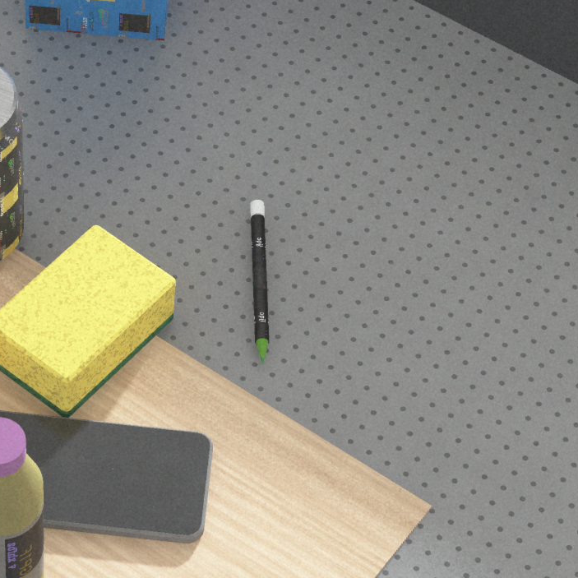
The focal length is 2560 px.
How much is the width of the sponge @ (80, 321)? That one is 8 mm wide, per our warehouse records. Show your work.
8 mm can't be right, so I'll go by the picture.
Depth ≈ 156.3 cm
Opposite edges: (39, 275), (123, 365)
Apparent size = √((123 - 39)² + (365 - 275)²) = 123 px
Physical size = depth · apparent size / focal length = 156.3 · 123 / 2560 = 7.5 cm
